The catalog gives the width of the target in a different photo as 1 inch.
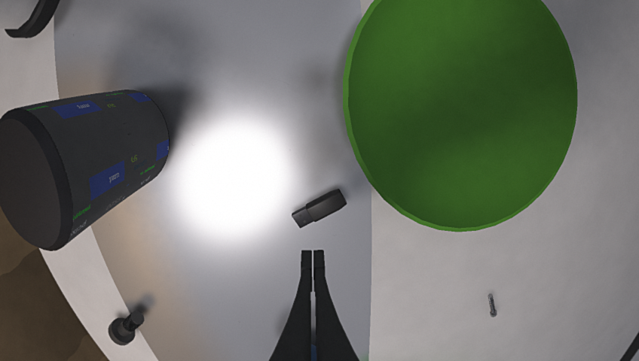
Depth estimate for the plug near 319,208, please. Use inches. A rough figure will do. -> 8 inches
